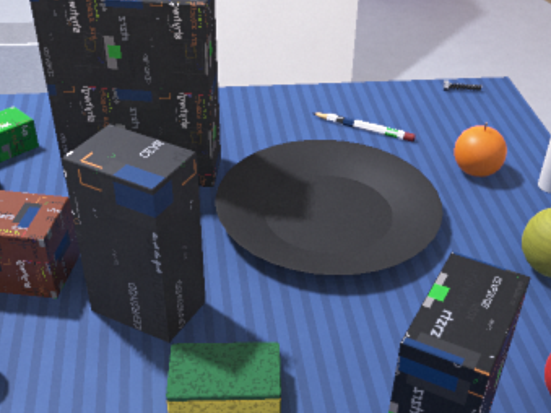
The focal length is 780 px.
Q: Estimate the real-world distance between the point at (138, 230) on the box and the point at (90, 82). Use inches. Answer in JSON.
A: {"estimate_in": 10.2}
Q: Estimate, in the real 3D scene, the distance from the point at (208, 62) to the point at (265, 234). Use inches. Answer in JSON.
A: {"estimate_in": 7.3}
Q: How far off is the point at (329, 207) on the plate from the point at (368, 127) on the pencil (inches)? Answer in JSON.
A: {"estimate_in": 7}
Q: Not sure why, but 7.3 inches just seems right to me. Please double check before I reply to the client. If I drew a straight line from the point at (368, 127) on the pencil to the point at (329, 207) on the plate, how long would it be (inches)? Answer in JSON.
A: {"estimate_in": 7}
